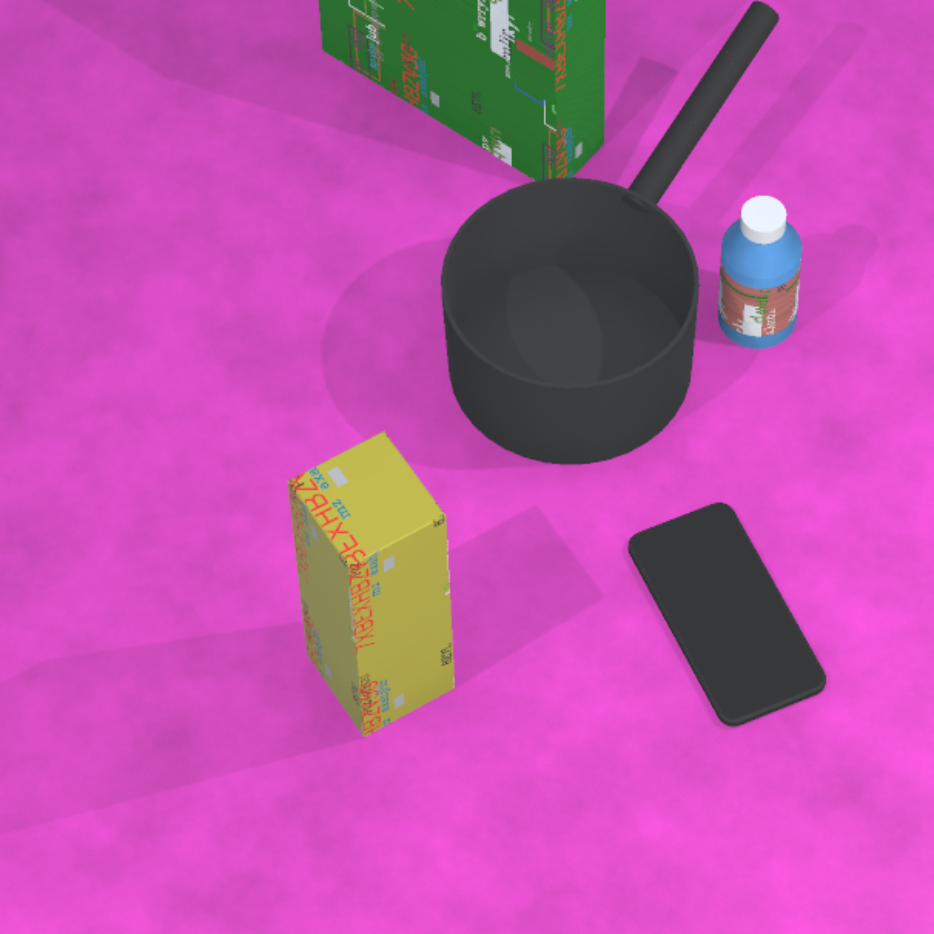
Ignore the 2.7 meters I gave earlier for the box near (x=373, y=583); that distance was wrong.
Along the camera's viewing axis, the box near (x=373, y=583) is 2.48 meters out.
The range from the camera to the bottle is 2.72 meters.
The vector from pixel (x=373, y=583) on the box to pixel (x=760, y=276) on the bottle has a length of 0.39 meters.
